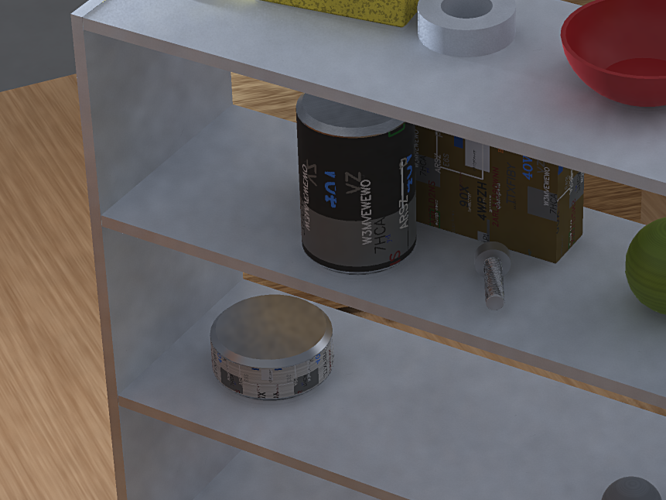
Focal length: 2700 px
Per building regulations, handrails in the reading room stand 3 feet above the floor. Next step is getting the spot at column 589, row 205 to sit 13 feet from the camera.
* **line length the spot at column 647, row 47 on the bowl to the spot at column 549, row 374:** 2 feet
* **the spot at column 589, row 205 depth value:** 7 feet
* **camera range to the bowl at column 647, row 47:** 5 feet
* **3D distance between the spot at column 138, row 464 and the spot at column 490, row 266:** 1 foot
